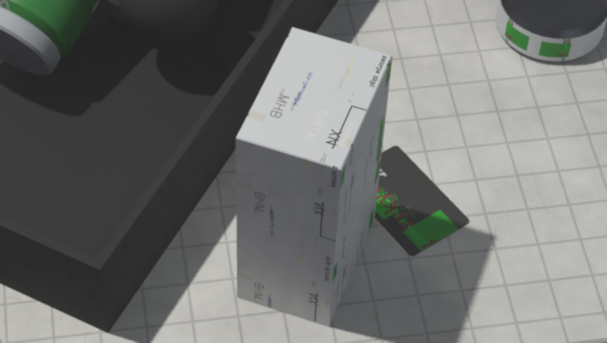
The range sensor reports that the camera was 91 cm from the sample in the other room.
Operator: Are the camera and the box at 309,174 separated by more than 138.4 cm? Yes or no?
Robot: no
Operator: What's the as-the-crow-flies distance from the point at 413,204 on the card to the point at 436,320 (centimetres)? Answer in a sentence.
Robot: The distance is about 9.8 cm.
